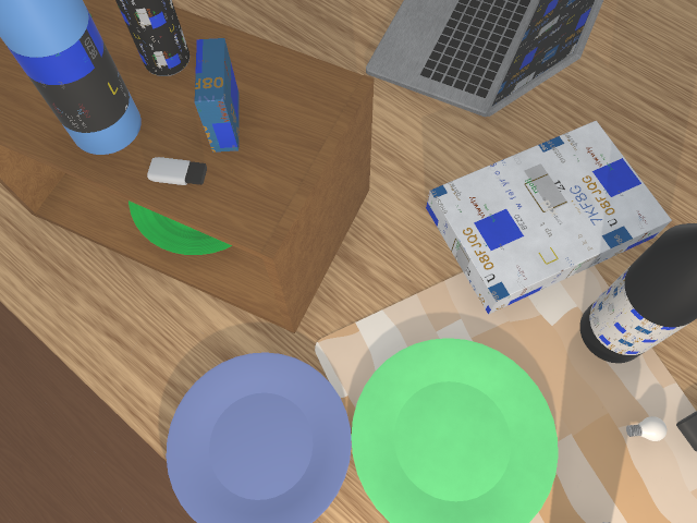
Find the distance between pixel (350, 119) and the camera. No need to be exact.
27 inches
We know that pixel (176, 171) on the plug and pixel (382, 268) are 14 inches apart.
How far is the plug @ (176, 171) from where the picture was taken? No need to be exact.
27 inches
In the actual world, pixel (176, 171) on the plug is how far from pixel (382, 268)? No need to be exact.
14 inches
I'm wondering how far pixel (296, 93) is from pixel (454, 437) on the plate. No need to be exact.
19 inches
